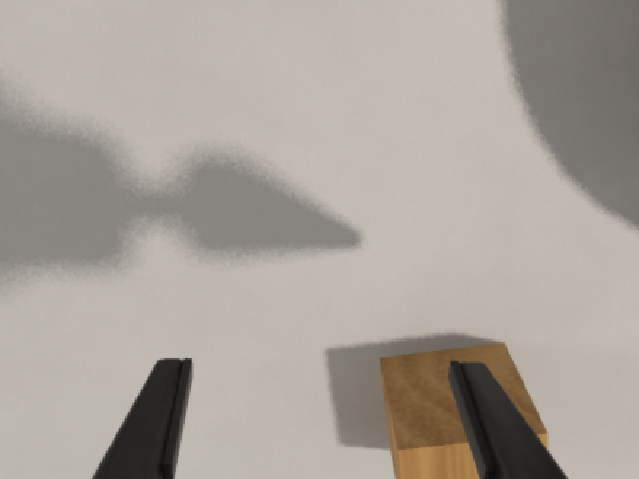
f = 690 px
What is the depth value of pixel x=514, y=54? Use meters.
0.189
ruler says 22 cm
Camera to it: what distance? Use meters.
0.22
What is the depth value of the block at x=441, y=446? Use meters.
0.231
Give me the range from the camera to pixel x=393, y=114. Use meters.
0.227
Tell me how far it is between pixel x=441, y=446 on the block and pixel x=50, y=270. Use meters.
0.149
